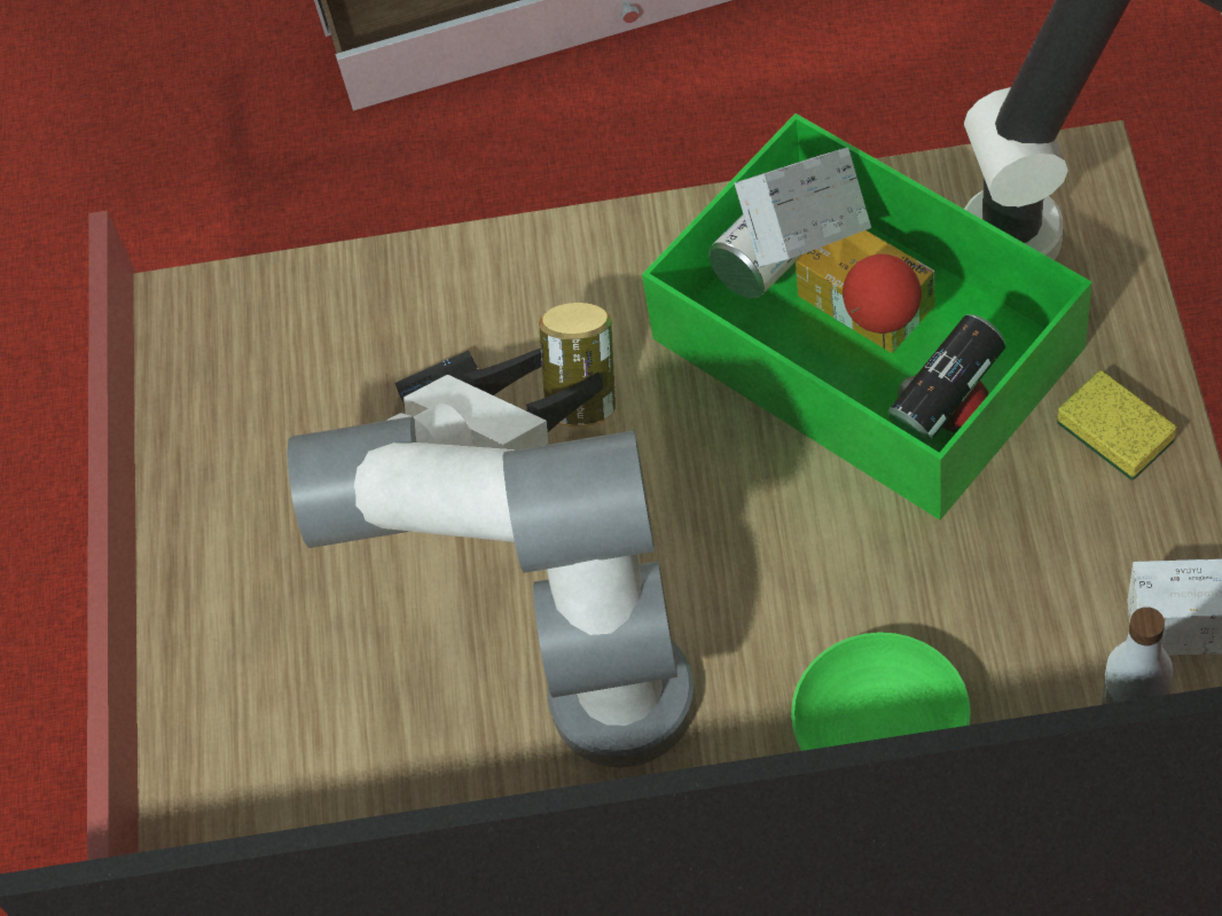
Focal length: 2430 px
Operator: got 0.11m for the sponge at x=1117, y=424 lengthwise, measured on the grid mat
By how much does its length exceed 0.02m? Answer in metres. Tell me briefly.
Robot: That comes to 0.09m.
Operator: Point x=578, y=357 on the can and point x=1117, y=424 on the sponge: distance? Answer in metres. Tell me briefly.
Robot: Straight line: 0.57m.
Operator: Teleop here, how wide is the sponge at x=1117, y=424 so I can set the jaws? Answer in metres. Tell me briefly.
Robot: 0.08m wide.
